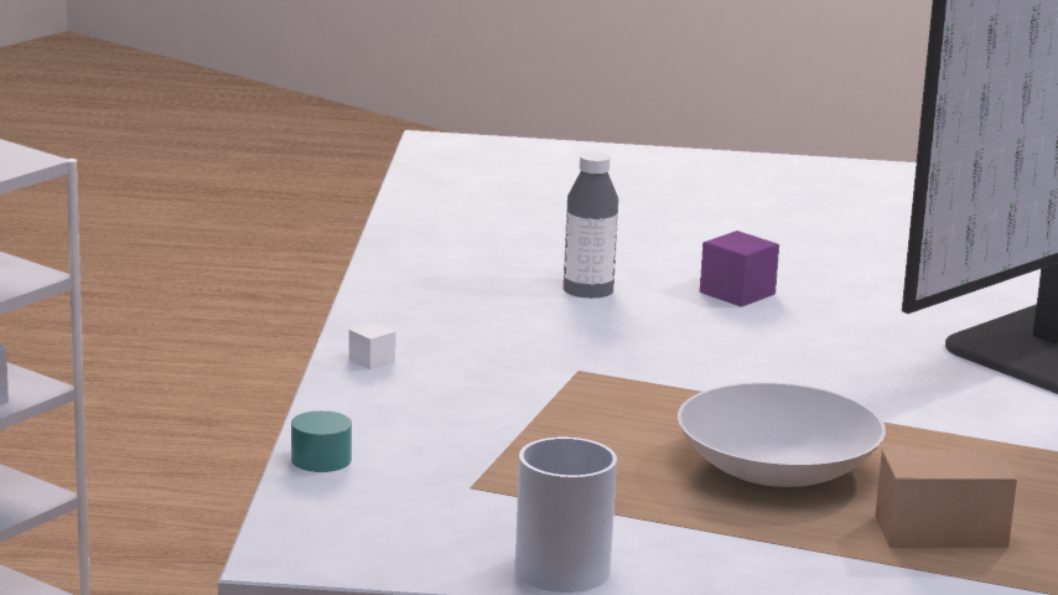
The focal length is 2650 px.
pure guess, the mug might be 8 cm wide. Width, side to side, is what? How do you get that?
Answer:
Distance ≈ 202.1 cm
Edge pixels: (517, 512), (612, 517)
Apparent size = √((612 - 517)² + (517 - 512)²) = 95 px
Actual size = distance × apparent size / focal length = 202.1 × 95 / 2650 = 7.2 cm
